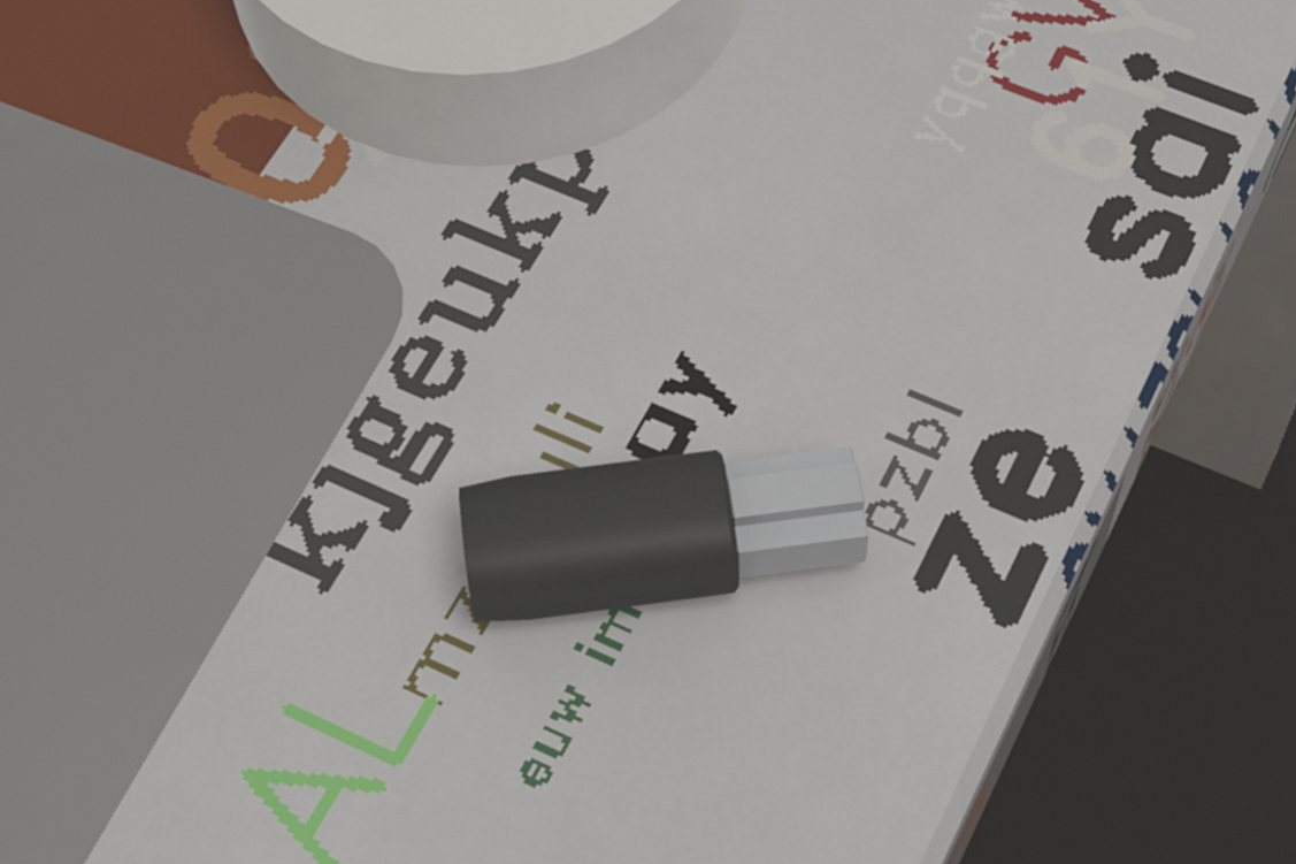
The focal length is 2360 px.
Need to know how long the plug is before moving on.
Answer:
approximately 4.5cm
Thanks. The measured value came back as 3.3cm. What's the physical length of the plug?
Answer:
3.3cm
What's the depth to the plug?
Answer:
approximately 19.2cm
